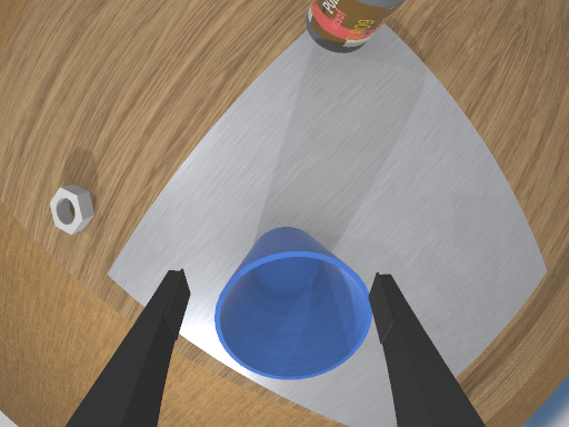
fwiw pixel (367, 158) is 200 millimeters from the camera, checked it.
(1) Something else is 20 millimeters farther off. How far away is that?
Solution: That comes to 220 millimeters.
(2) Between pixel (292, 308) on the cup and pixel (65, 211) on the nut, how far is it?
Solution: It comes to 210 millimeters.
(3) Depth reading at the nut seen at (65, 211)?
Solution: 189 millimeters.
